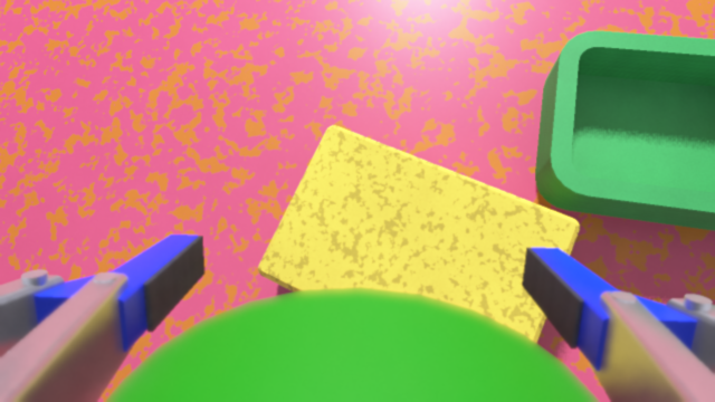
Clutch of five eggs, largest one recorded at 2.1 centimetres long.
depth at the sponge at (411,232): 17.9 centimetres
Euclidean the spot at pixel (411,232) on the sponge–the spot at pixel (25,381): 13.6 centimetres
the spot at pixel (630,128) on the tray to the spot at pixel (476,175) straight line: 7.2 centimetres
